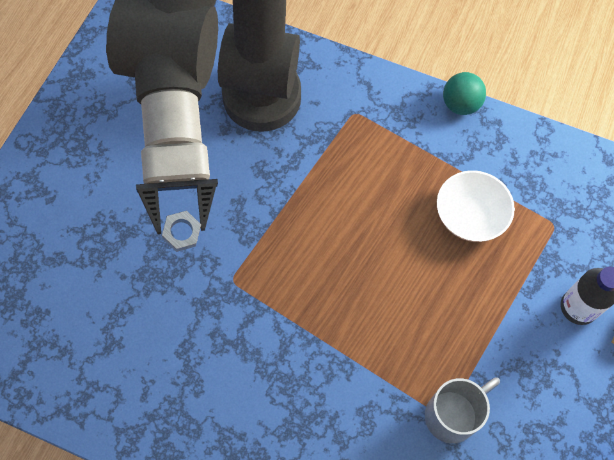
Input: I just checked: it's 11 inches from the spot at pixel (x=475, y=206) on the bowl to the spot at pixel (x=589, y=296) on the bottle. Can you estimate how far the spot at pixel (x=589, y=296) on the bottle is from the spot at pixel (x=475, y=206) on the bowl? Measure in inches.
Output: According to the information above, 11 inches.
